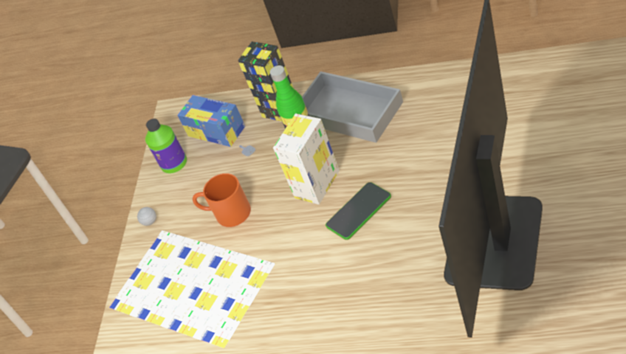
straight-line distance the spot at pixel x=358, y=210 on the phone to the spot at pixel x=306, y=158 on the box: 16cm
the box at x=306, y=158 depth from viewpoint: 196cm
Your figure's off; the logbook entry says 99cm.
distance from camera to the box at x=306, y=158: 99cm
